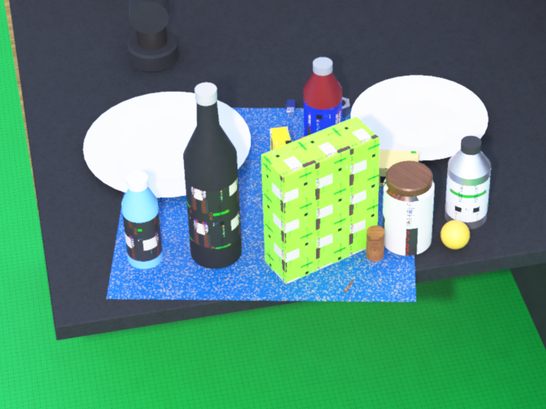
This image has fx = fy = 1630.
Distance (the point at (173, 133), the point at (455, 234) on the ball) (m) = 0.51
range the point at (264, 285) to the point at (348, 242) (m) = 0.14
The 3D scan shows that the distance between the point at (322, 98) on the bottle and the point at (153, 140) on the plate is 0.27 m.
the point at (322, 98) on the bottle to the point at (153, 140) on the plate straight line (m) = 0.27
